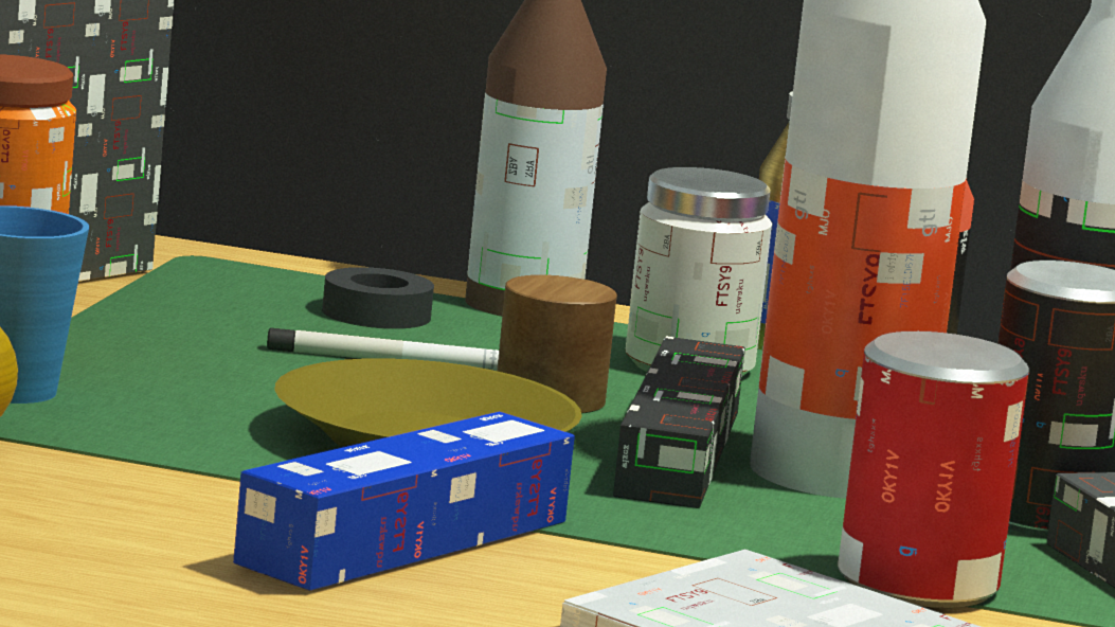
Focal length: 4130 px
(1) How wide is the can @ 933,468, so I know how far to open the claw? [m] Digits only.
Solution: 0.07
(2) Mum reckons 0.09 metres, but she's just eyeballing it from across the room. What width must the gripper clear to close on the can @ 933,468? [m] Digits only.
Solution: 0.07
